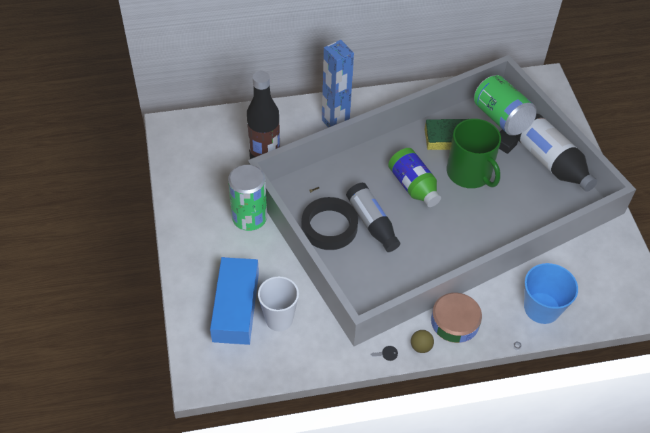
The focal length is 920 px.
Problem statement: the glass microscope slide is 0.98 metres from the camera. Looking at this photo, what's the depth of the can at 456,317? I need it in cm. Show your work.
Real size ≈ 8.2 cm
Edges: (433, 311), (480, 323)
Apparent size = √((480 − 433)² + (323 − 311)²) = 49 px
Depth = focal length × real size / apparent size = 920 × 8.2 / 49 = 154.0 cm
